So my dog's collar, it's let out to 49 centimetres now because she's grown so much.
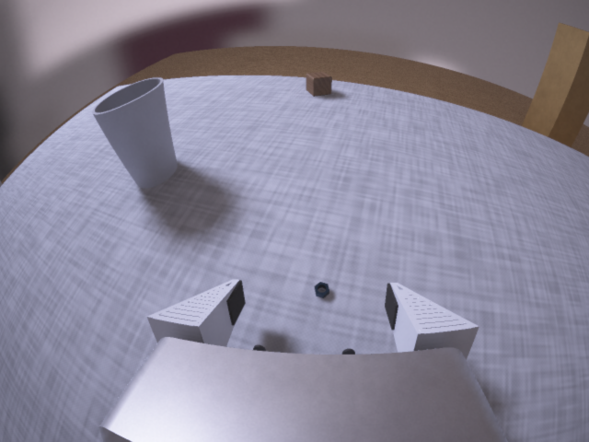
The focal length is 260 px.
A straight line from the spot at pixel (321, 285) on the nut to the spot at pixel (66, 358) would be 22.8 centimetres long.
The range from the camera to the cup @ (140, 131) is 21.6 centimetres.
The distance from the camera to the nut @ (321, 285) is 18 centimetres.
